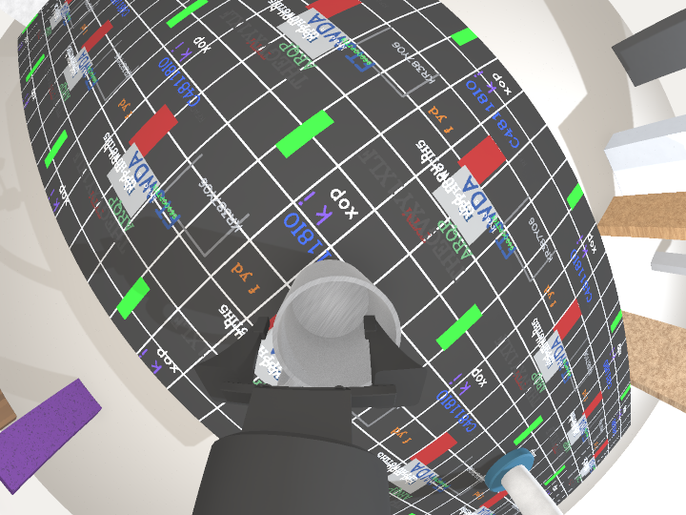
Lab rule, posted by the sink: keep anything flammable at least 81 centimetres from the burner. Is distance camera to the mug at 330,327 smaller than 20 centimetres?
No.

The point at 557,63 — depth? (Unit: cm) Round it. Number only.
111

